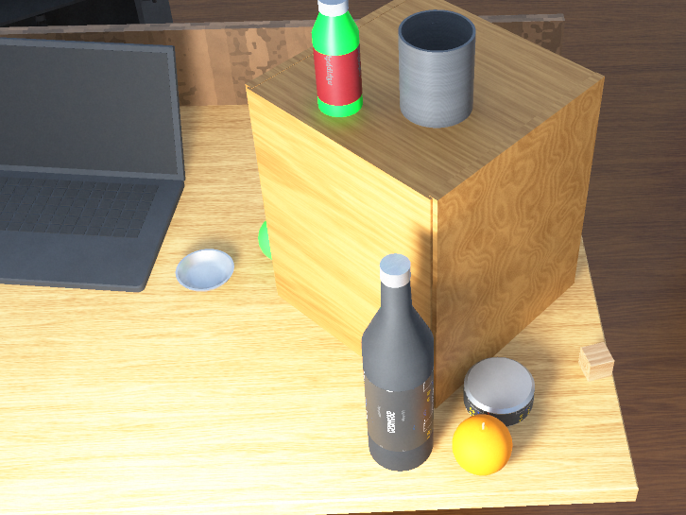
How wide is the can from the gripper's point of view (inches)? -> Approx. 3.4 in.
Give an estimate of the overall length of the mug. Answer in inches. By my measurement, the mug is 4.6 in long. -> 4.6 in.
